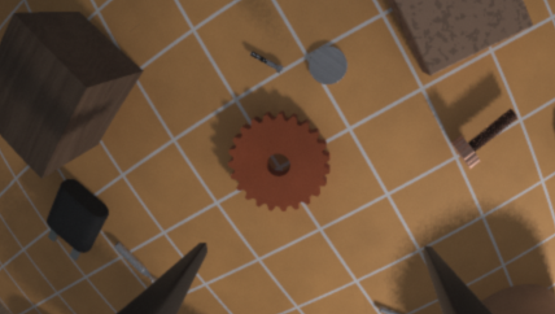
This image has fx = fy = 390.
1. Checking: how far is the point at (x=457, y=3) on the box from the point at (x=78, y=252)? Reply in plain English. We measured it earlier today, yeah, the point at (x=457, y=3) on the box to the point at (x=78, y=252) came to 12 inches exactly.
A straight line from the point at (x=457, y=3) on the box to the point at (x=78, y=252) would be 12 inches long.
